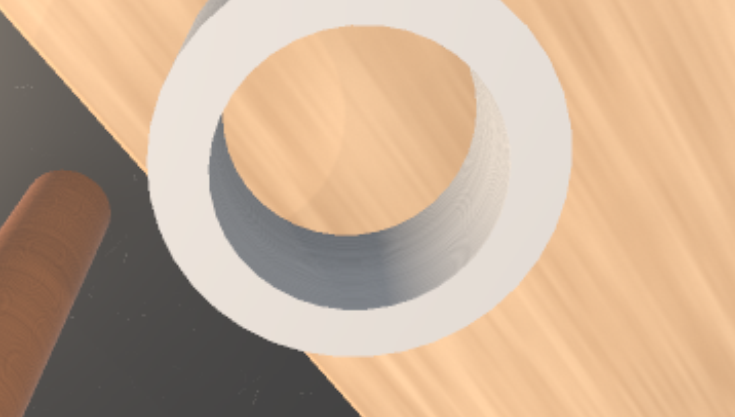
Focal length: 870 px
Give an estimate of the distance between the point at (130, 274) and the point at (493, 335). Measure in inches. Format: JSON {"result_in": 28.7}
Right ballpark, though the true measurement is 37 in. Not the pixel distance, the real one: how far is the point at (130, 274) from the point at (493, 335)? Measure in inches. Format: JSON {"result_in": 37}
